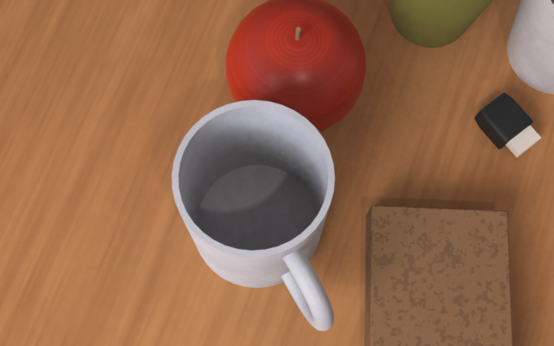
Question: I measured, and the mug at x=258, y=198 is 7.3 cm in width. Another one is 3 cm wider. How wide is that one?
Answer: 10.3 cm

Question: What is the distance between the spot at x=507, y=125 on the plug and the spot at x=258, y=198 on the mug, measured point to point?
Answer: approximately 16.7 cm

